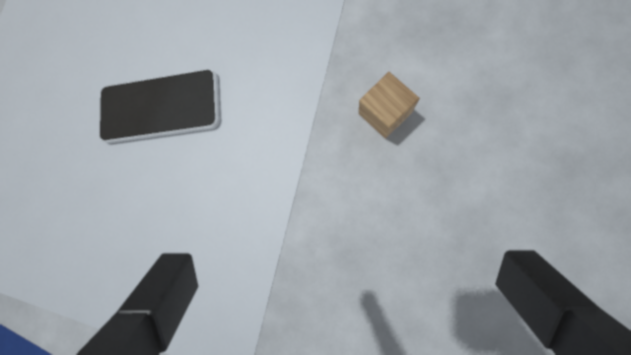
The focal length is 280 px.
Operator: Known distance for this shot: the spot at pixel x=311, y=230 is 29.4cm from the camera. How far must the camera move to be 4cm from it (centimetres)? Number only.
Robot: 25.4
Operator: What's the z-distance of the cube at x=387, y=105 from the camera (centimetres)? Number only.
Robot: 26.2
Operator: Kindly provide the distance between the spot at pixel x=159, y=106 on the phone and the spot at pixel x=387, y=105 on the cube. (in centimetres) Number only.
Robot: 25.5
